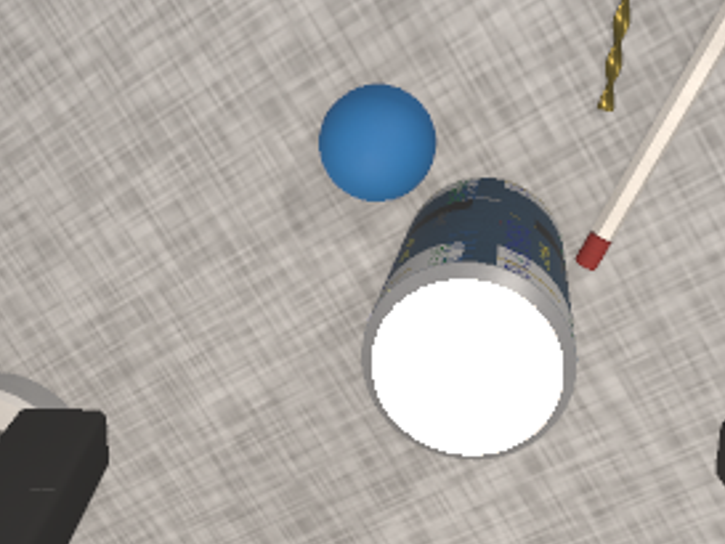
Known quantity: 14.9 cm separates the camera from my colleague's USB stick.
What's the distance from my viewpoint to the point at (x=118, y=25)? 39.1 cm
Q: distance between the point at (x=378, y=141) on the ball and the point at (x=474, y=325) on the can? 9.5 cm
